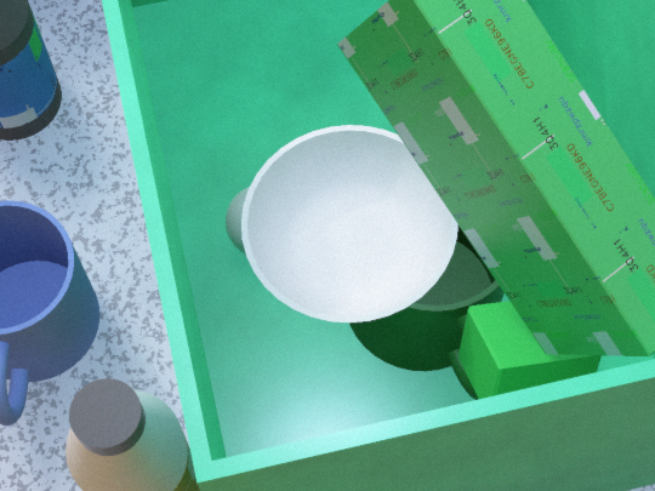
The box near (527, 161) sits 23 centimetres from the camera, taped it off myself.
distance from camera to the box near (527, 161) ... 23 centimetres
